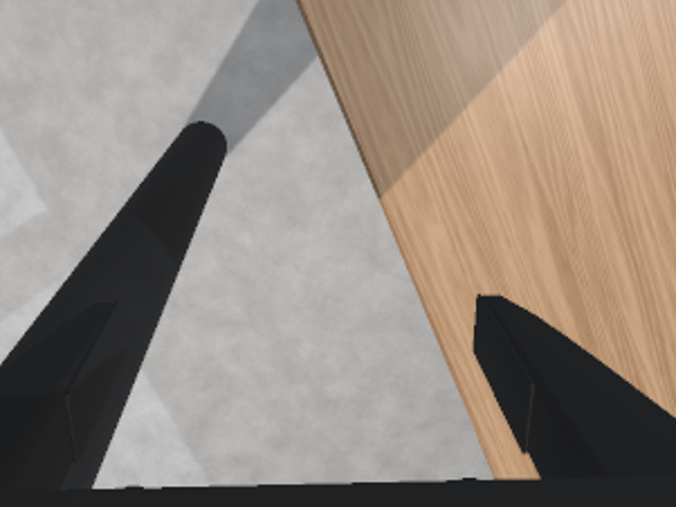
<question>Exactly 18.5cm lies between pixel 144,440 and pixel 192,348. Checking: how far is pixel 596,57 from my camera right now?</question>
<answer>20.6cm.</answer>
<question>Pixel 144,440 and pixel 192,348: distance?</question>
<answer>18.5cm.</answer>
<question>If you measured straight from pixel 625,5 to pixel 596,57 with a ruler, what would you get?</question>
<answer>1.7cm.</answer>
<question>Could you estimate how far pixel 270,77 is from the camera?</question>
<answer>83.5cm.</answer>
